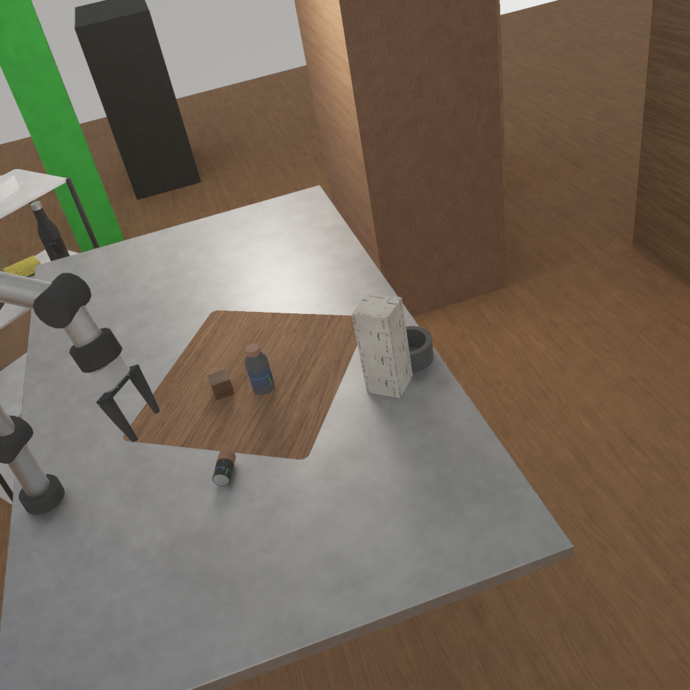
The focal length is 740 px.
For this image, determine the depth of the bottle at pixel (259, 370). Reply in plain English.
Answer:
The bottle at pixel (259, 370) sits 150 cm from the camera.
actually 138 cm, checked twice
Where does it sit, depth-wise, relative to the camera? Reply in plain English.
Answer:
Seen from the camera, the bottle at pixel (259, 370) lies at a depth of 138 cm.
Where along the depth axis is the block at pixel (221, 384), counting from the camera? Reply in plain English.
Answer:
The block at pixel (221, 384) is at a depth of 141 cm.
